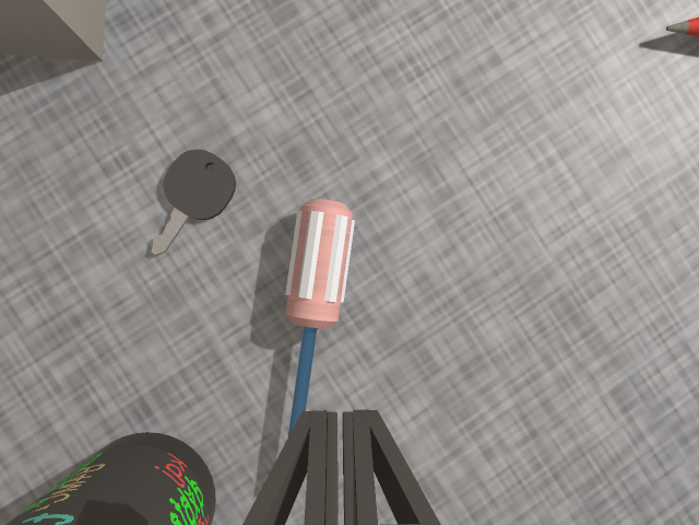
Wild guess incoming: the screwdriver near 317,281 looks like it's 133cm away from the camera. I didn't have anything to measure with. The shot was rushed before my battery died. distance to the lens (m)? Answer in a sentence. In camera coordinates, the screwdriver near 317,281 has a depth of 0.181 metres.
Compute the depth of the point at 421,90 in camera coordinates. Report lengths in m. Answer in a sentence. Along the camera's viewing axis, the point at 421,90 is 0.206 metres out.
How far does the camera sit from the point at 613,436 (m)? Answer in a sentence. Seen from the camera, the point at 613,436 lies at a depth of 0.206 metres.
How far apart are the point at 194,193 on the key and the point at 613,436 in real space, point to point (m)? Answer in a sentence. The 3D distance between the point at 194,193 on the key and the point at 613,436 comes to 0.189 metres.
